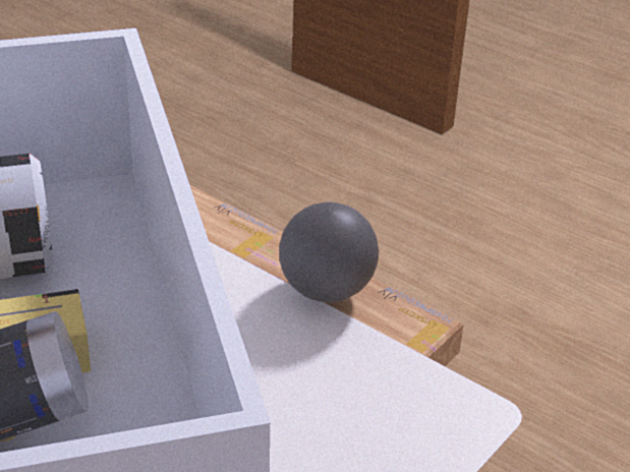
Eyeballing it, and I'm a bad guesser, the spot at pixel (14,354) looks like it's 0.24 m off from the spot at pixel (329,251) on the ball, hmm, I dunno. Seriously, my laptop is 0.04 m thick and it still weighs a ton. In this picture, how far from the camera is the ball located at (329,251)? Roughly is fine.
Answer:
0.74 m
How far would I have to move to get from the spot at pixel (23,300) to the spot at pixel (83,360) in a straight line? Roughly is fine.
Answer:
0.05 m
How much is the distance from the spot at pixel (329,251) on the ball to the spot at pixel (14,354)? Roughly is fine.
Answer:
0.22 m
